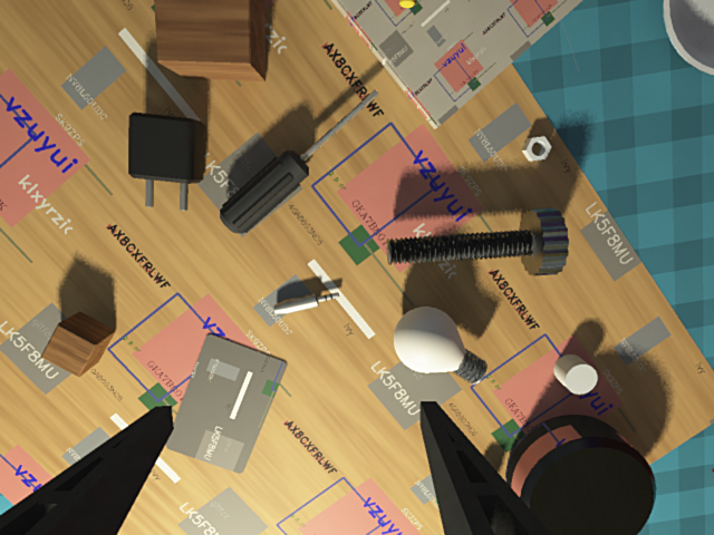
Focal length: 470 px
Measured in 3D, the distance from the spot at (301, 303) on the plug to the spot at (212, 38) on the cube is 15 cm.
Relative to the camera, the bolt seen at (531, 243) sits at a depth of 26 cm.
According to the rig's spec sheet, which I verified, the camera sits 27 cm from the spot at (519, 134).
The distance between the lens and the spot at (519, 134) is 27 cm.
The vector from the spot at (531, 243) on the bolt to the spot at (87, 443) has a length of 30 cm.
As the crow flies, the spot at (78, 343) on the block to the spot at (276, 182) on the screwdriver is 14 cm.
